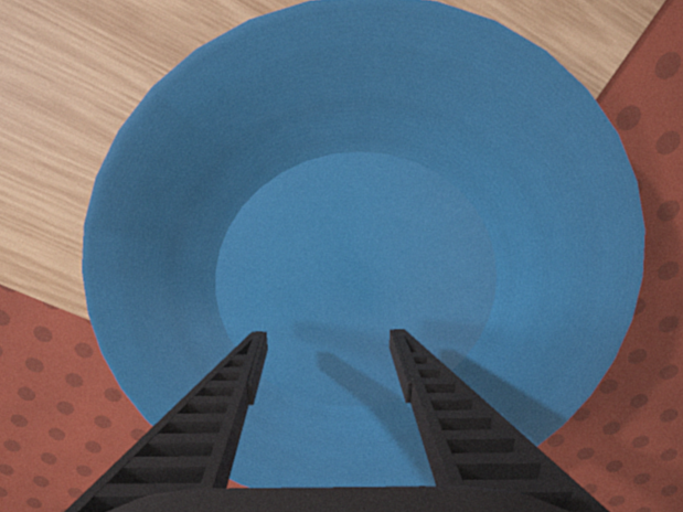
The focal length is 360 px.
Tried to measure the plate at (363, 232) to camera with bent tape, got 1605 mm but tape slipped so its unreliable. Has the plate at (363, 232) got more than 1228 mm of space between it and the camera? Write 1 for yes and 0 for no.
0
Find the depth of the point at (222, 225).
It's about 153 mm away.
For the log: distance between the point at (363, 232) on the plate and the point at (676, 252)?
Just about 144 mm.
